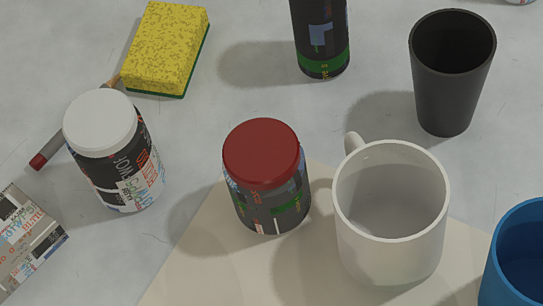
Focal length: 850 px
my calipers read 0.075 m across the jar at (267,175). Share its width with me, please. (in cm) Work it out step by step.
True size ≈ 7.5 cm, as given
There's nothing to calculate: the width is 7.5 cm.
